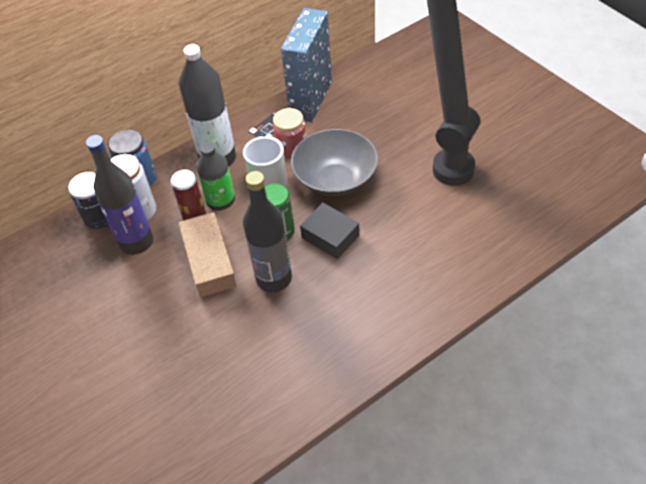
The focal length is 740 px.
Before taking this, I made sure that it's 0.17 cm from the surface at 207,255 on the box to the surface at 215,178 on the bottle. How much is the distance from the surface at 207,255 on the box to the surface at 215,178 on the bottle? That 0.17 cm doesn't fit this picture. I'd estimate 0.17 m.
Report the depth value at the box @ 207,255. 1.51 m.
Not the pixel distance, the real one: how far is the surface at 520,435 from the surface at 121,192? 1.29 m.
